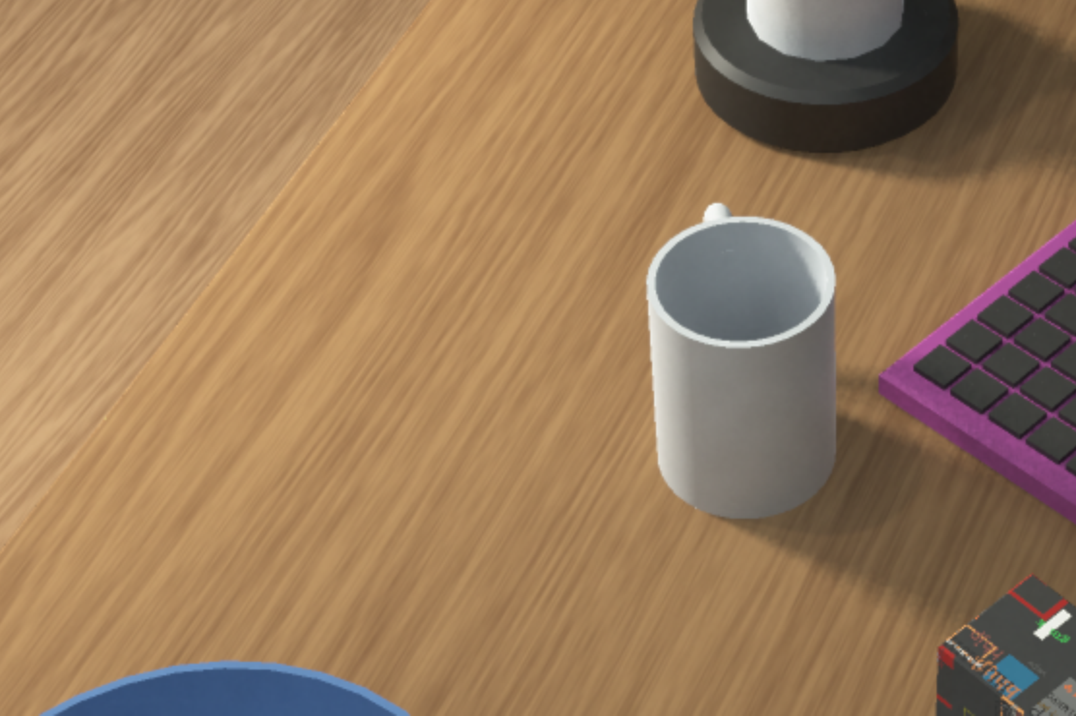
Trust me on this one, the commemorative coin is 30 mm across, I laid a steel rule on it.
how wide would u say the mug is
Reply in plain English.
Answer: The mug has a width of 67 mm.
